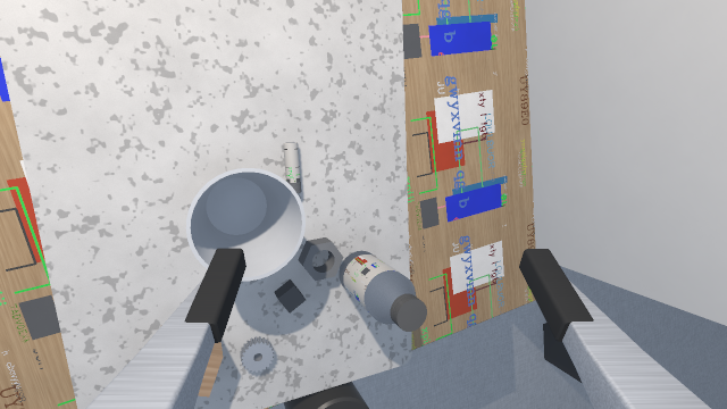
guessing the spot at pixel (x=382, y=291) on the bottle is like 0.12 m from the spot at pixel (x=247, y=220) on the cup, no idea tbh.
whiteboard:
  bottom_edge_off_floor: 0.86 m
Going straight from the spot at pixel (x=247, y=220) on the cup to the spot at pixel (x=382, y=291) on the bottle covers 0.15 m.
